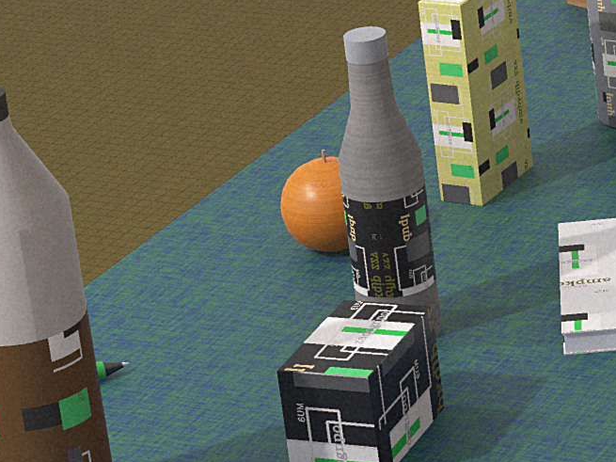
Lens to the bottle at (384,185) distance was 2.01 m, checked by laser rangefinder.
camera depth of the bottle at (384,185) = 2.01 m.
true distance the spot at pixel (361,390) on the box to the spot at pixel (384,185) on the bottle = 0.18 m.
